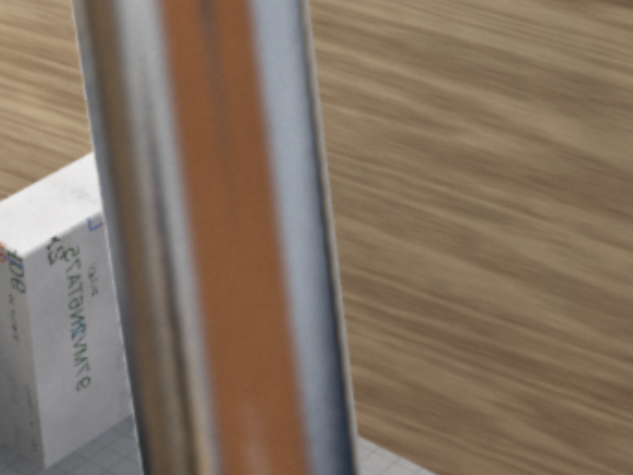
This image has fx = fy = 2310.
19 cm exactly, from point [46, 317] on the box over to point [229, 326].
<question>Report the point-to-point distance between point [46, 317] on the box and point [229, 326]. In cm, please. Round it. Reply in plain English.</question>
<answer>The straight-line distance between point [46, 317] on the box and point [229, 326] is 19 cm.</answer>
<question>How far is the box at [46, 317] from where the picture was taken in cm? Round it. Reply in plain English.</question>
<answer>The distance between the lens and the box at [46, 317] is 52 cm.</answer>
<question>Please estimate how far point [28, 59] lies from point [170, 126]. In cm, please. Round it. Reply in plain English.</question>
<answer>The Euclidean distance from point [28, 59] to point [170, 126] measures 51 cm.</answer>
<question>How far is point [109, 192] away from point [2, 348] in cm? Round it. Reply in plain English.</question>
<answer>Going straight from point [109, 192] to point [2, 348] covers 20 cm.</answer>
